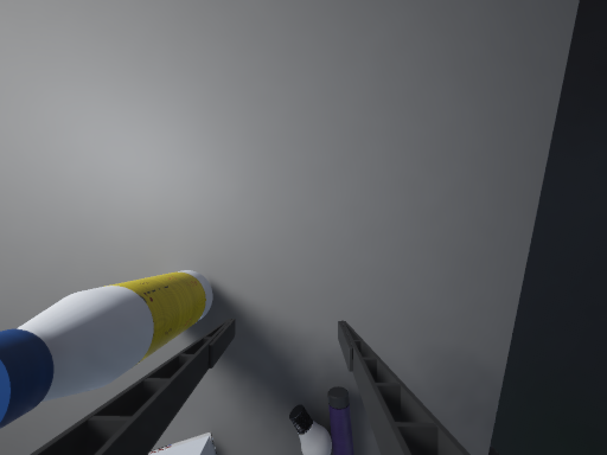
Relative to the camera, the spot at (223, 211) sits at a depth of 22 cm.
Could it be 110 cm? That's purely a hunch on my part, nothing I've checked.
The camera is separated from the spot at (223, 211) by 22 cm.
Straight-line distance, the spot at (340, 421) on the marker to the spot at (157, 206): 23 cm.
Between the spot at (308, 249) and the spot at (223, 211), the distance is 8 cm.
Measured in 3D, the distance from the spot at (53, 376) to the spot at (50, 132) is 24 cm.
